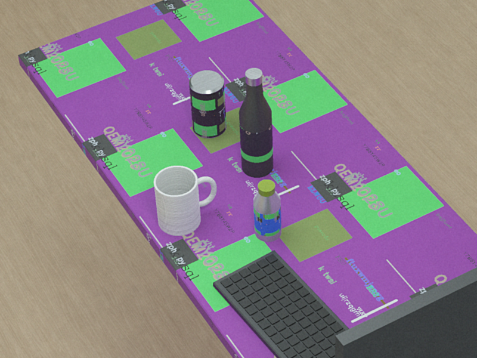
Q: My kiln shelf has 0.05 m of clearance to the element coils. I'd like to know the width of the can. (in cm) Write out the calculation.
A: Distance ≈ 276.2 cm
Edge pixels: (191, 105), (225, 103)
Size in pixels = √((225 − 191)² + (105 − 103)²) = 34 px
Focal length ≈ 1460 px
True size = distance × size in pixels / focal length = 276.2 × 34 / 1460 = 6.4 cm
